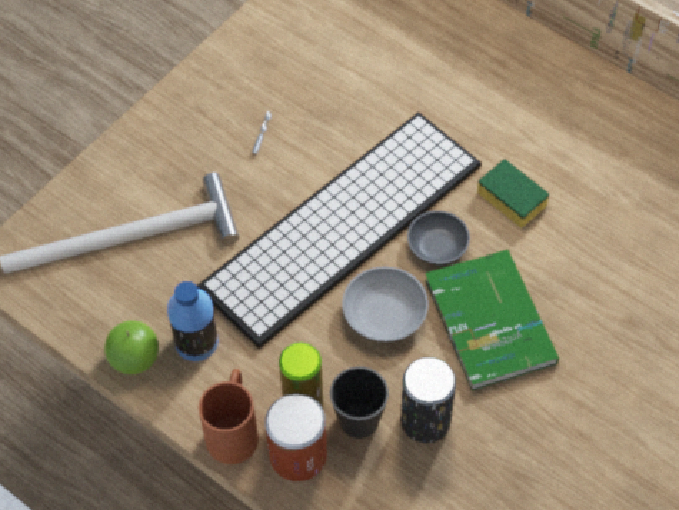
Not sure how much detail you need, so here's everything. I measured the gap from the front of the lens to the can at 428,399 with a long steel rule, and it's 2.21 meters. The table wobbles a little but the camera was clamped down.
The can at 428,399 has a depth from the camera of 2.21 meters.
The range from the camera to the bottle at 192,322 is 2.32 meters.
